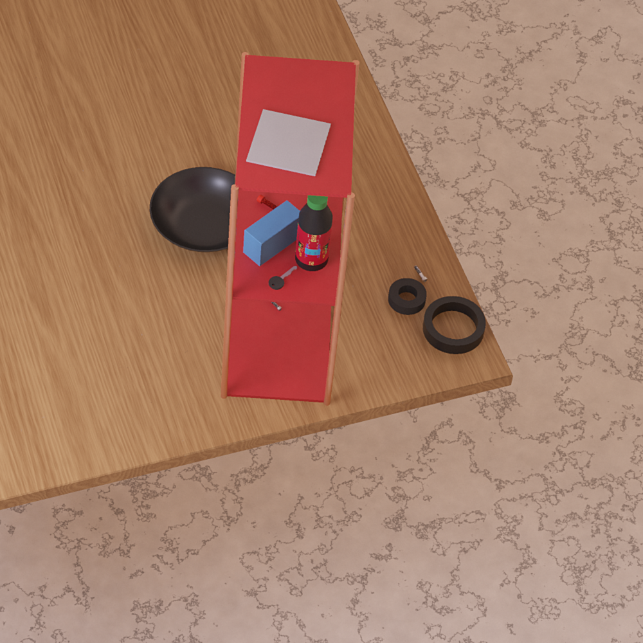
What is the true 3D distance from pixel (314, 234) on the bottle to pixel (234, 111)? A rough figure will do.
~0.7 m.

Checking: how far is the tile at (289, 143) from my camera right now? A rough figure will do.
~3.3 m.

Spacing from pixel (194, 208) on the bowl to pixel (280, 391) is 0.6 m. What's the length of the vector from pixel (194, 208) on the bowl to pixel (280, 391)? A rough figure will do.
0.6 m.

